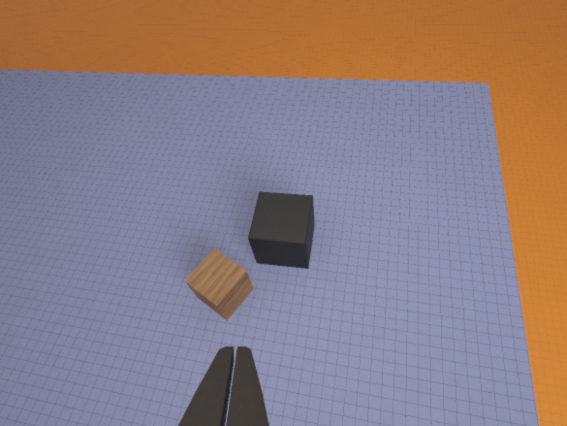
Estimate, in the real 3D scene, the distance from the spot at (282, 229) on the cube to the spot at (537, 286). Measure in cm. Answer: 110.1 cm
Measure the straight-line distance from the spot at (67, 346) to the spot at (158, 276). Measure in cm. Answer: 10.3 cm
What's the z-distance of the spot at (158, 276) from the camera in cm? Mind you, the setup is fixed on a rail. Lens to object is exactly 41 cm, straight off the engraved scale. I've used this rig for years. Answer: 41 cm
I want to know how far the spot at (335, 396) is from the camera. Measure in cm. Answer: 32.6 cm
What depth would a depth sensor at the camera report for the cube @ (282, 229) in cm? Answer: 36.1 cm
